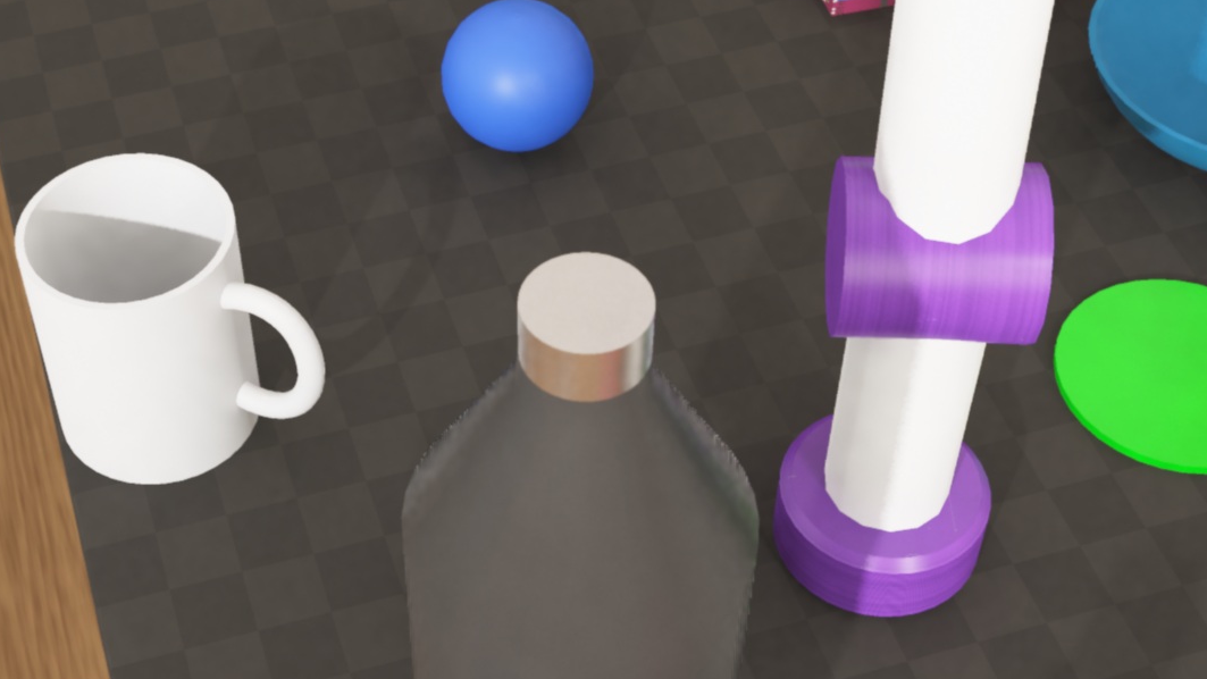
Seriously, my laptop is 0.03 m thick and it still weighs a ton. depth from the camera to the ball 0.892 m
